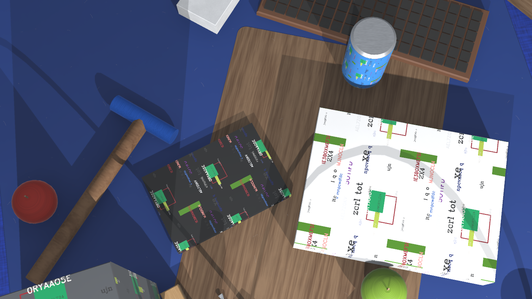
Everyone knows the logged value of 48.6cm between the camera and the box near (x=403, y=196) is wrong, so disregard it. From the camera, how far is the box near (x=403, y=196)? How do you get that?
Actual span ≈ 28.2 cm
Opposite edges: (305, 178), (501, 214)
Span in the image = sqrt((501 - 305)^2 + (214 - 178)^2) = 199 px
Focal length ≈ 640 px
Depth = focal length * actual span / span in the image = 640 * 28.2 / 199 = 90.7 cm
